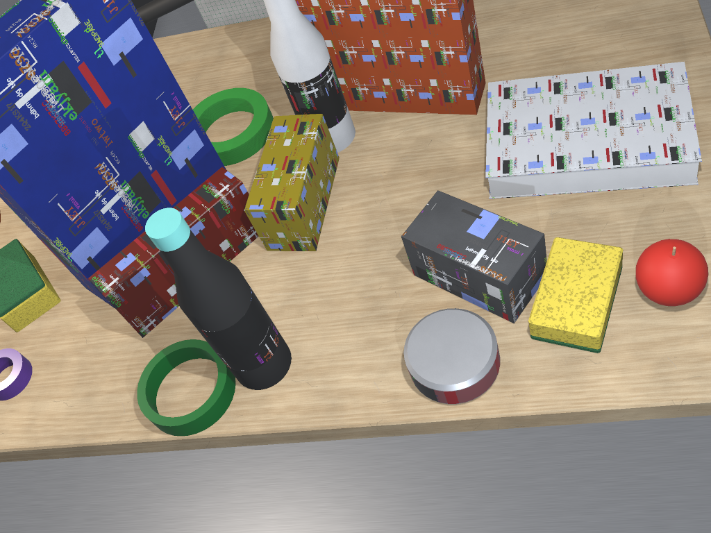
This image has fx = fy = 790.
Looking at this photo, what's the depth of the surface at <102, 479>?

165.7 centimeters.

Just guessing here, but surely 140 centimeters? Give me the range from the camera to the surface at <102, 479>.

165.7 centimeters.

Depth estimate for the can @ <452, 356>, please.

70.9 centimeters.

